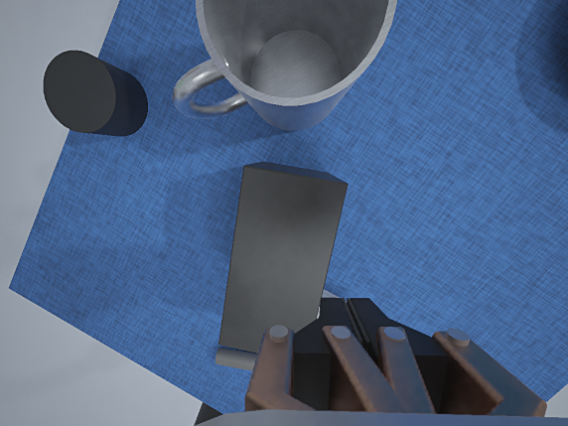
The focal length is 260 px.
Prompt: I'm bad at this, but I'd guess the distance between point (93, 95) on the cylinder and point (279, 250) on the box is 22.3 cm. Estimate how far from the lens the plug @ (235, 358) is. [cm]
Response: 25.2 cm

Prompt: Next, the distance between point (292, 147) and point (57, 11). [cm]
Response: 117 cm

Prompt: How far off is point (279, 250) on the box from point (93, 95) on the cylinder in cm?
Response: 17 cm

